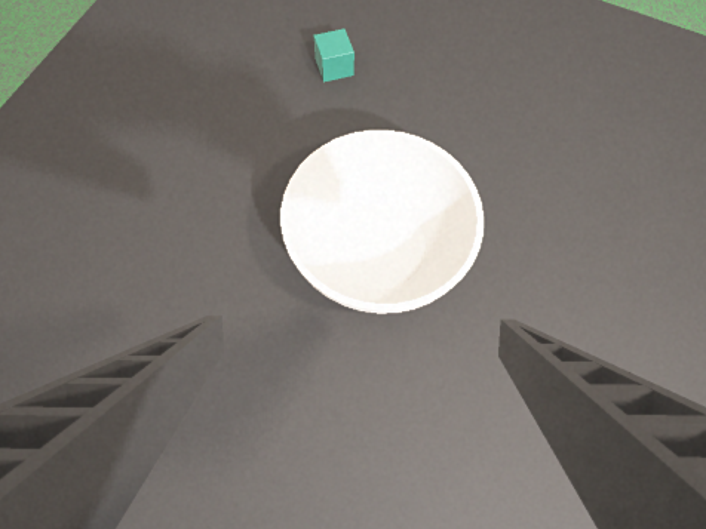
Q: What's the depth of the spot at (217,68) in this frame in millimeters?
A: 351mm
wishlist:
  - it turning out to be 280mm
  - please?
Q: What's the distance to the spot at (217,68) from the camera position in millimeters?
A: 351mm
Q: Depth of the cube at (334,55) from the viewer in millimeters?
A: 330mm
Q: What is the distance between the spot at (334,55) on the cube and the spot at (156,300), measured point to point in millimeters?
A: 179mm
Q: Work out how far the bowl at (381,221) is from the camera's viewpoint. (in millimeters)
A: 305mm
